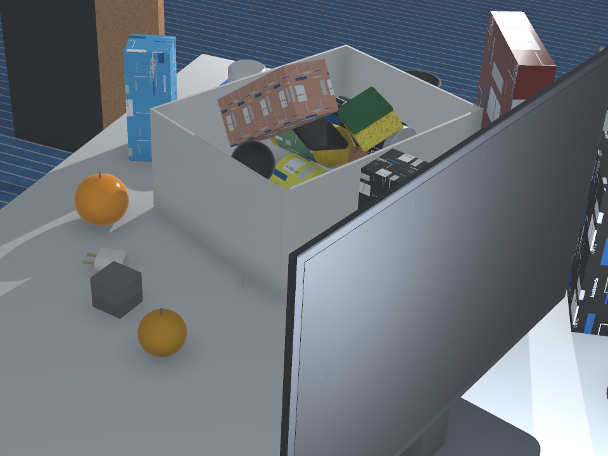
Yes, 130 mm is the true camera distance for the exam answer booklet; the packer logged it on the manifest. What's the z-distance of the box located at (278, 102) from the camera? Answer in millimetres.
1414 mm
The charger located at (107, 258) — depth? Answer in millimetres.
1452 mm
